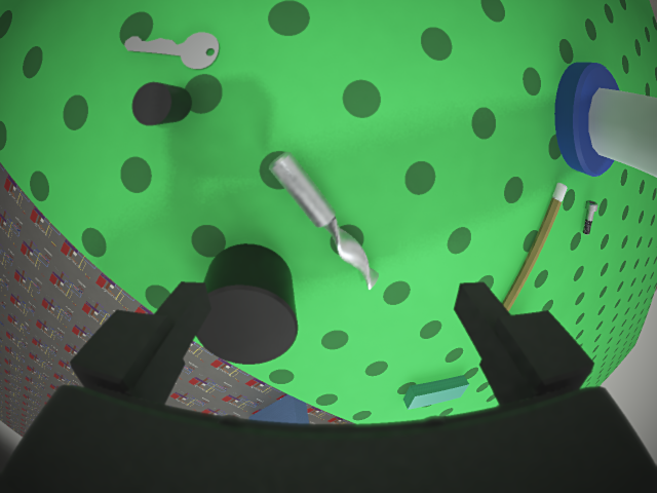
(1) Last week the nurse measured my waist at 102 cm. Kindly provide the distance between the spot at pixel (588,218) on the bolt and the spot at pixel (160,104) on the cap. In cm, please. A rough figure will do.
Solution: about 31 cm
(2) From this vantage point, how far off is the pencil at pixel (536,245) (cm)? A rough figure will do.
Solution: about 18 cm
